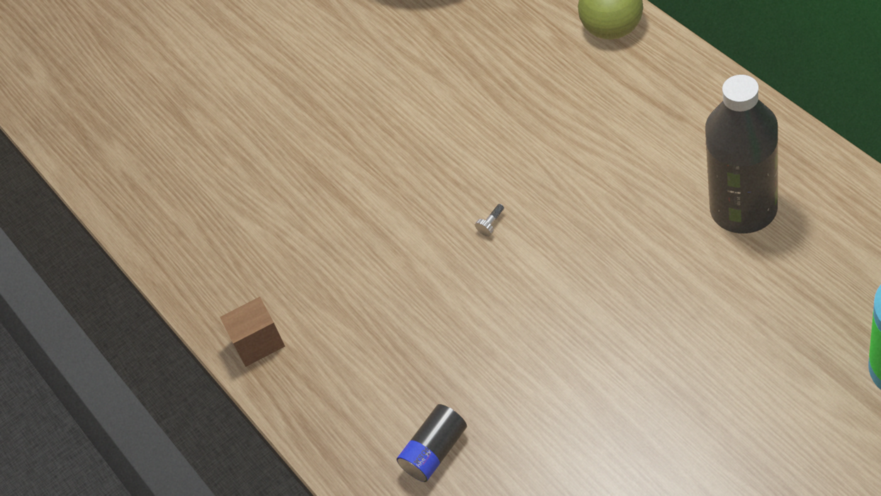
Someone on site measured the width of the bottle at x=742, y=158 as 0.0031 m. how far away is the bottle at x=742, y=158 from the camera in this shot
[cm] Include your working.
0.0031 m can't be right, so I'll go by the picture.
Actual size ≈ 6.2 cm
Endpoints: (707, 154), (778, 154)
Apparent size = 778 - 707 = 71 px
Focal length ≈ 1520 px
Depth = focal length · actual size / apparent size = 1520 · 6.2 / 71 = 132.7 cm
